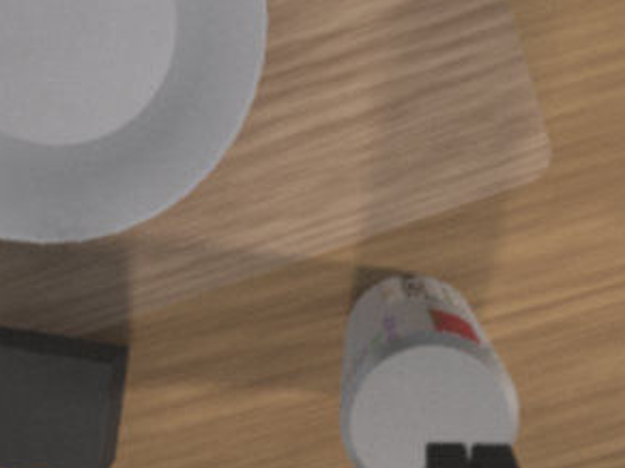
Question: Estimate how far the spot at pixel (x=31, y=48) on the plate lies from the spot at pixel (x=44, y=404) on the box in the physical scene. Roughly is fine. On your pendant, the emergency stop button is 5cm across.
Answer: Roughly 17cm.

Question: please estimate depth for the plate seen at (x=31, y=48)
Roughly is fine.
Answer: I'd say 40cm.

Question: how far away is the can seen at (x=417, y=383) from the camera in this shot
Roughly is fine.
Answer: The can seen at (x=417, y=383) sits about 29cm away.

